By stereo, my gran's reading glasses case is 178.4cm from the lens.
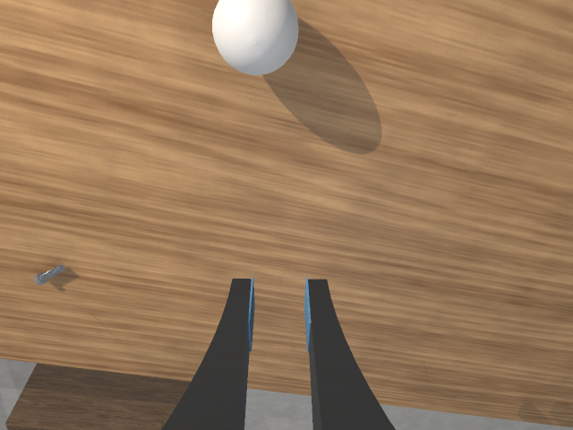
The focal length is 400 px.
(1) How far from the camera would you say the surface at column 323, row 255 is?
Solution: The surface at column 323, row 255 sits about 32.6cm away.
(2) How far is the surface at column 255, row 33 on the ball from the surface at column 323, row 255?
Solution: Somewhere around 19.1cm.
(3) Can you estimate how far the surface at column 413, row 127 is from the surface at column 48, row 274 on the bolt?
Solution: Close to 30.3cm.
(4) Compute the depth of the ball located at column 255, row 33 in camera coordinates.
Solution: It's roughly 18.1cm from the lens.
